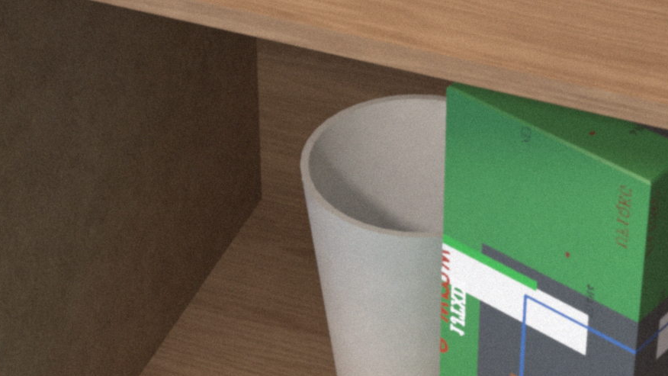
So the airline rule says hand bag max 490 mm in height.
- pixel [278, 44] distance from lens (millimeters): 1013
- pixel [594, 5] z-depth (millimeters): 714
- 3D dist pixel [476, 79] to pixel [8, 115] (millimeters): 188
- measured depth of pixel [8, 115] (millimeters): 810
